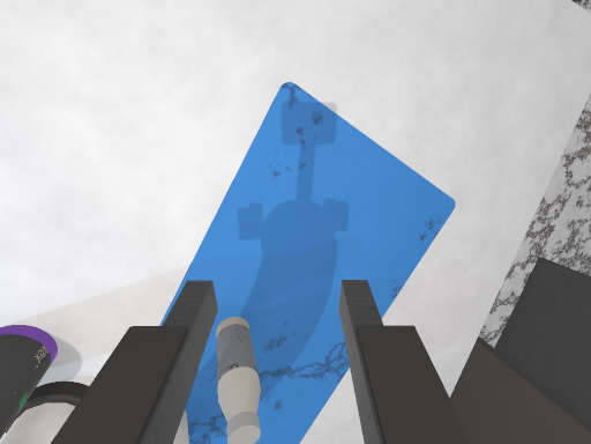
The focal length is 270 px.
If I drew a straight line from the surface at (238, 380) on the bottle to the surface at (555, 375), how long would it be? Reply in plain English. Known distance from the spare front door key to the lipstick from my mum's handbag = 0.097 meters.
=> The segment joining the surface at (238, 380) on the bottle and the surface at (555, 375) has a length of 2.03 meters.
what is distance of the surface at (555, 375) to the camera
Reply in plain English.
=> The distance between the lens and the surface at (555, 375) is 1.466 meters.
